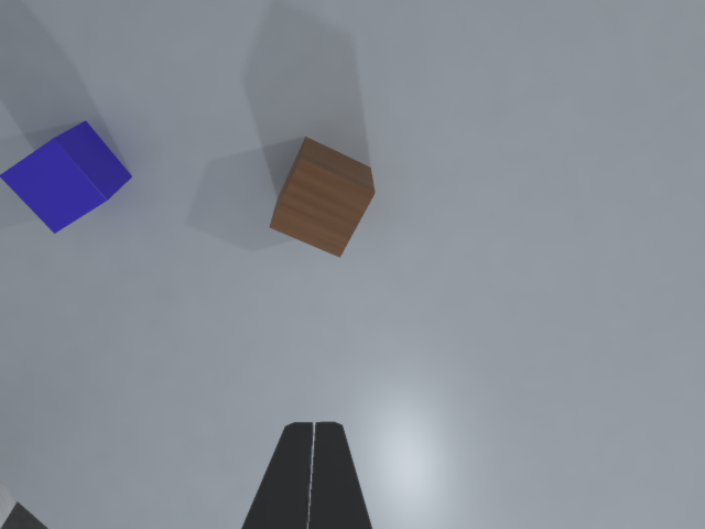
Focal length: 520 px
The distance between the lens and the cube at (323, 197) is 25.2 cm.
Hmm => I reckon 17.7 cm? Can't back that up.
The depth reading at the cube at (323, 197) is 25.2 cm.
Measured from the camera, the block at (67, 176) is 24.8 cm away.
